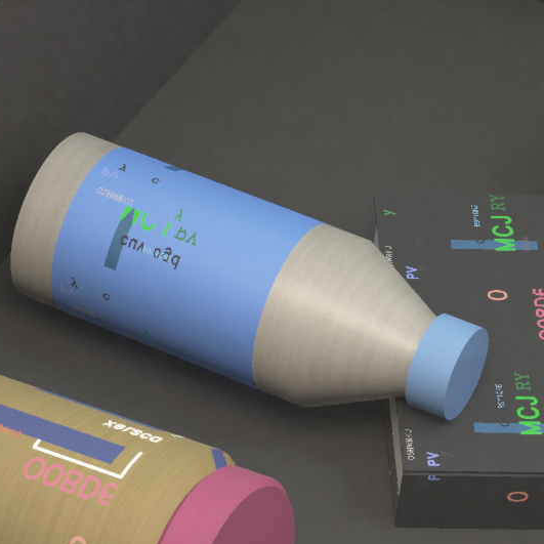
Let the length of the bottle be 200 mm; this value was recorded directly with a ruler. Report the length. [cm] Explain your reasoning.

Actual size ≈ 20.0 cm (from the question)
So the length is 20.0 cm.
